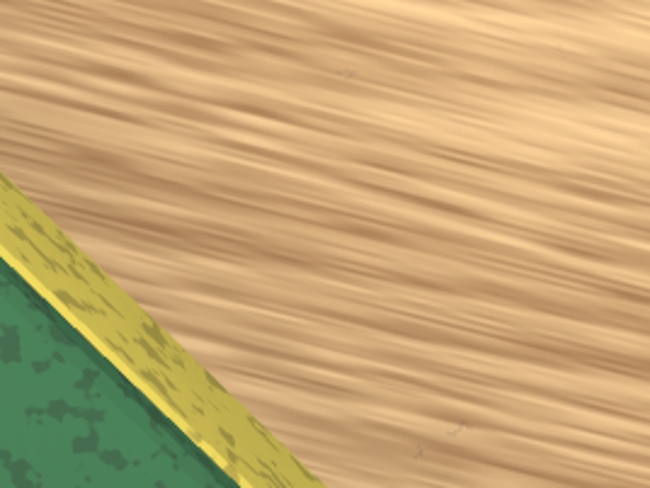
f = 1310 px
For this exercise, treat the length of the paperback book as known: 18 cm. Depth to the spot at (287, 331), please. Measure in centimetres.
13.6 centimeters
